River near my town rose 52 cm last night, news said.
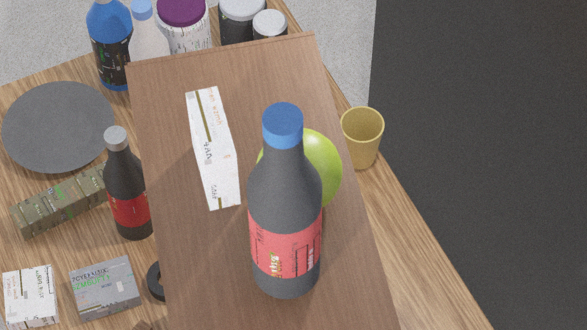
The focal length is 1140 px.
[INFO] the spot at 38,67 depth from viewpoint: 274.2 cm
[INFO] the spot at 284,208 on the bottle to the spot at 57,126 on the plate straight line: 97.8 cm
